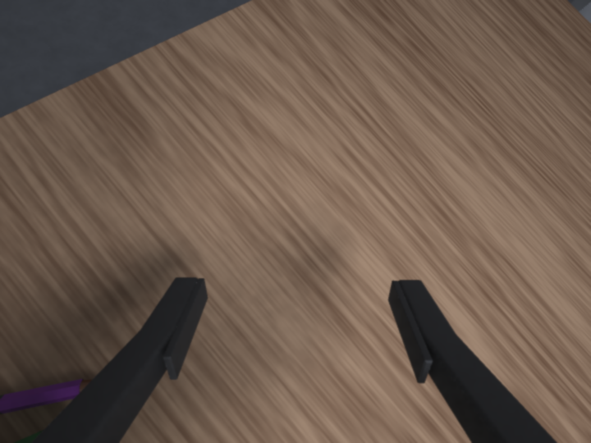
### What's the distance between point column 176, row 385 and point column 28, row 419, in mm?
61 millimetres

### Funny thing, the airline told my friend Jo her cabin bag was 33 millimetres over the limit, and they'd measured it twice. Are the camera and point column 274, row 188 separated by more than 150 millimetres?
Yes

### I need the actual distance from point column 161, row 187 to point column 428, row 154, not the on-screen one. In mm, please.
180 millimetres

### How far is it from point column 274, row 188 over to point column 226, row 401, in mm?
117 millimetres

